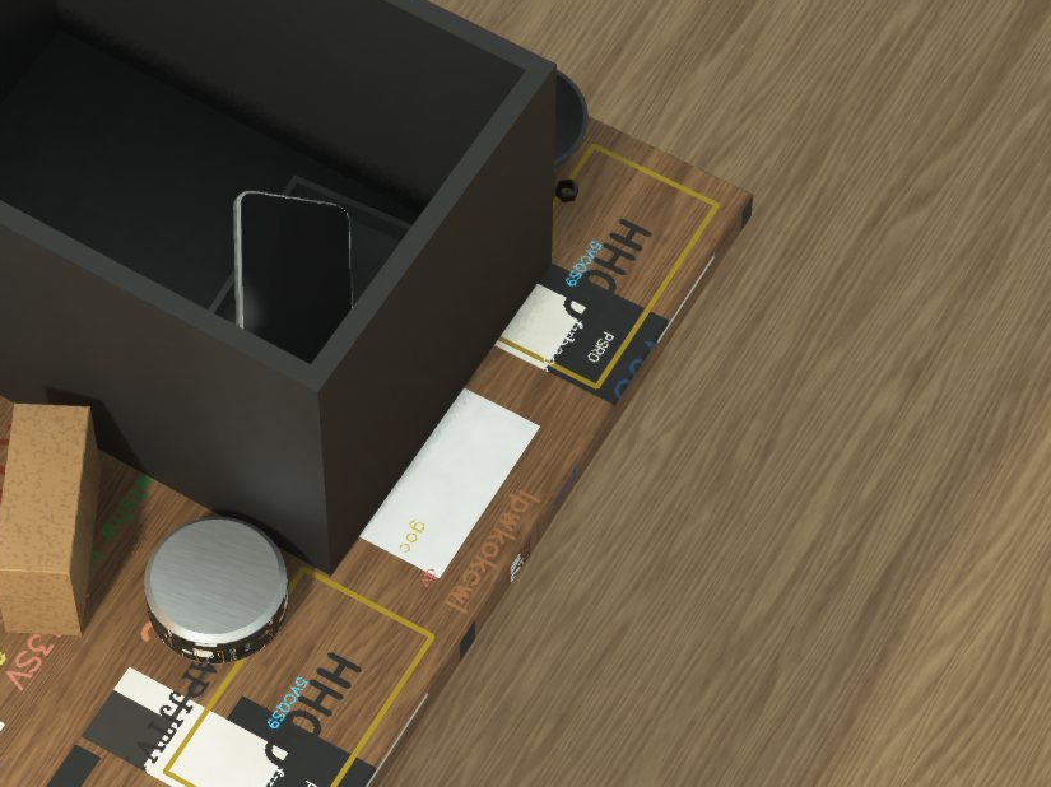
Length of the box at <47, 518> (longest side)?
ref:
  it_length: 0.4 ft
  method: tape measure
0.4 ft

